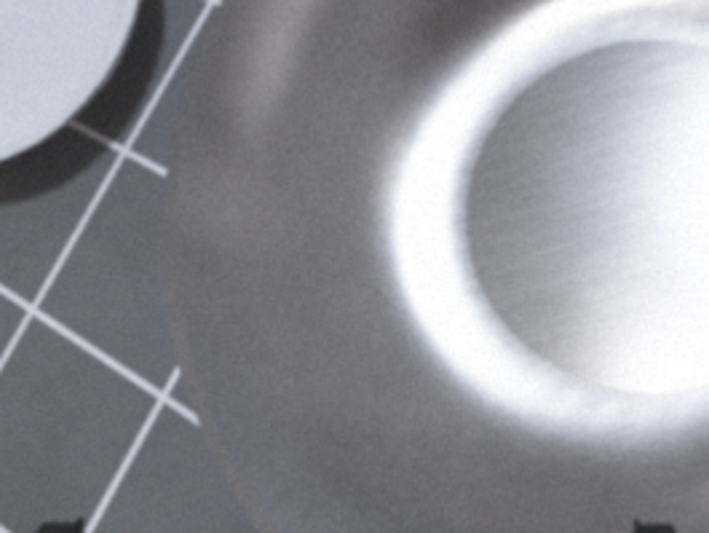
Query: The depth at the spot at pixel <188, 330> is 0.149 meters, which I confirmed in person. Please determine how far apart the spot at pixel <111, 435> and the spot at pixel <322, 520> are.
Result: 0.073 meters
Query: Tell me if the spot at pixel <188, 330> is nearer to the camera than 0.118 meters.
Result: no
